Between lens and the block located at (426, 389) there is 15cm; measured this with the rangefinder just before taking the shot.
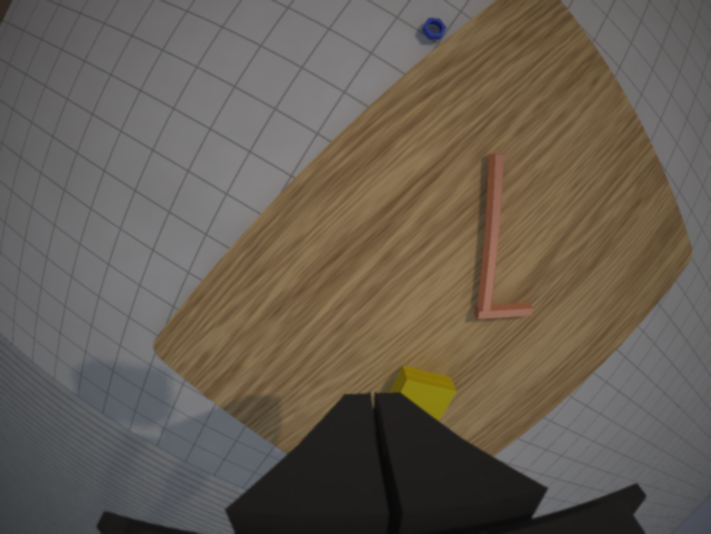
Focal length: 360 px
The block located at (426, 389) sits 15cm from the camera.
